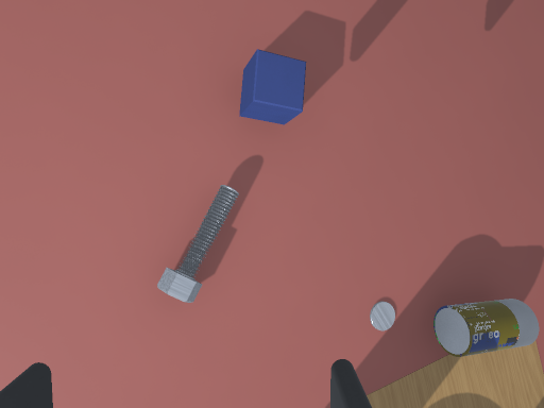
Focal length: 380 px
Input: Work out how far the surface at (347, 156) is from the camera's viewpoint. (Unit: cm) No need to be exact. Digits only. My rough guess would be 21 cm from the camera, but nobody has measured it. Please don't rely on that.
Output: 25
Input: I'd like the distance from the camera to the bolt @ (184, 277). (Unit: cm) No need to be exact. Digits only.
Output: 19
